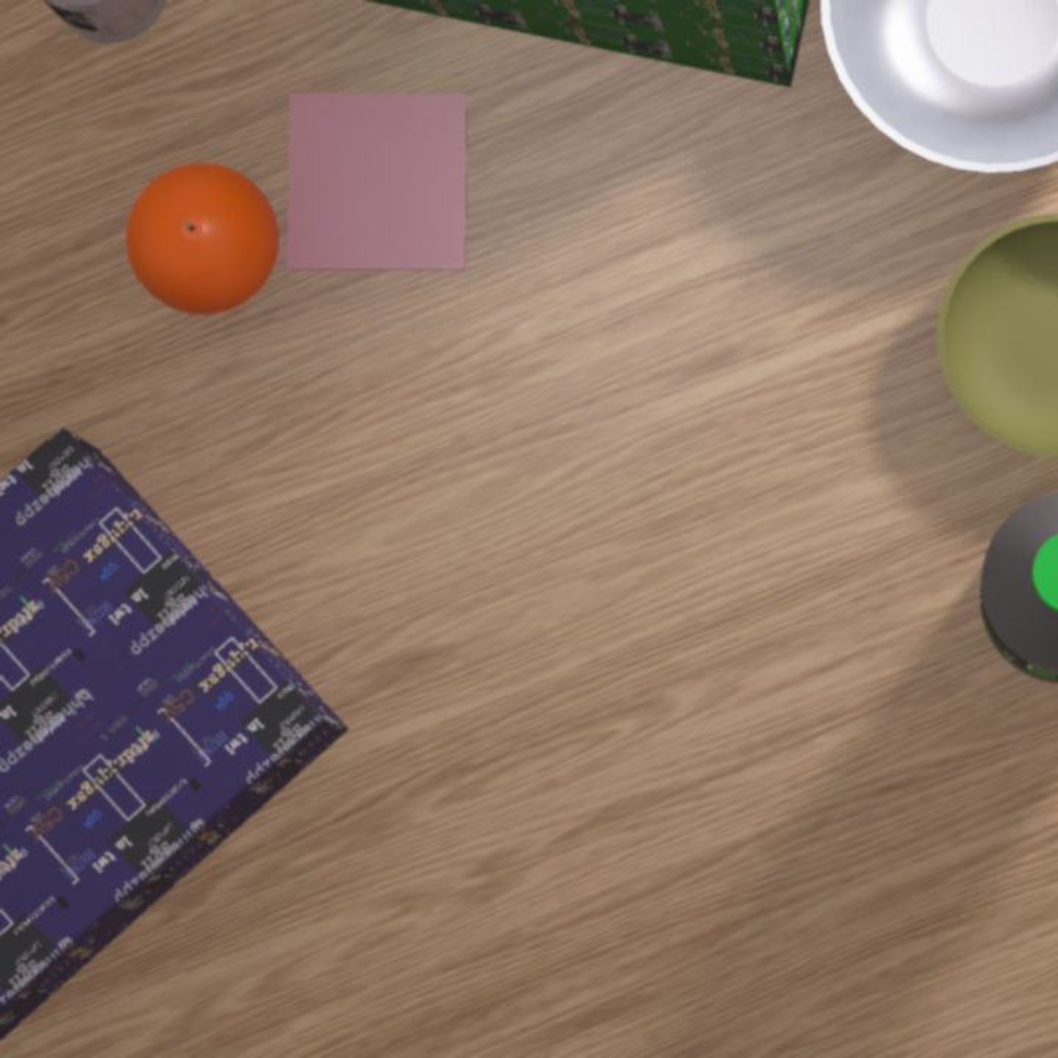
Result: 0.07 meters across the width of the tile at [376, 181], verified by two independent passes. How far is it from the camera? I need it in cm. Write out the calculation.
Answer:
Physical size ≈ 7.0 cm (as stated)
Edges: (288, 182), (466, 182)
Apparent size = 466 − 288 = 178 px
Focal length ≈ 4930 px
Depth = focal length × physical size ÷ apparent size = 4930 × 7.0 ÷ 178 = 193.9 cm
